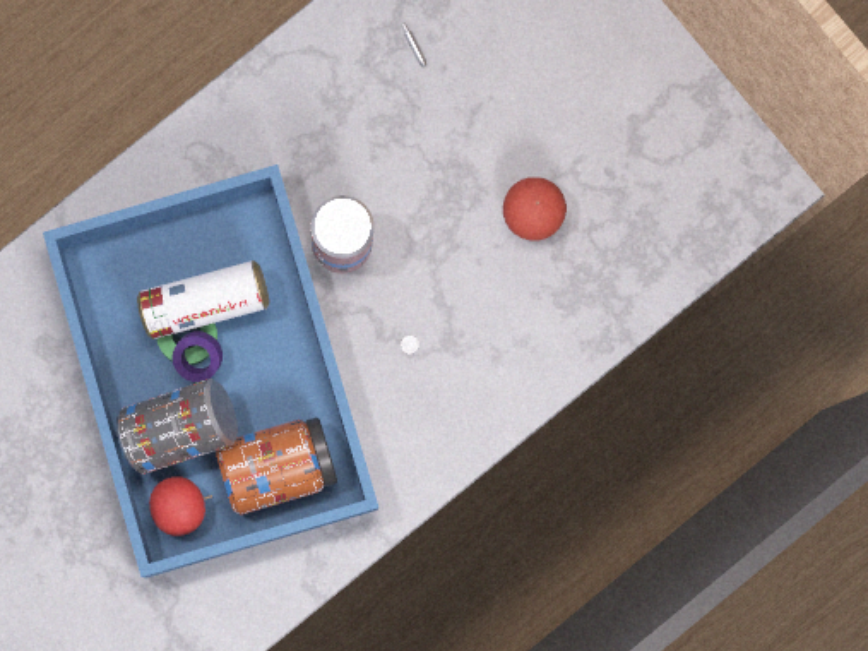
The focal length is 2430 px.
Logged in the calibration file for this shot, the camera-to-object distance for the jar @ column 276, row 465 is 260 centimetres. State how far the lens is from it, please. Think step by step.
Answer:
Distance from the camera = 260.0 cm (from the question)
There's nothing to calculate: the depth is 260.0 cm.
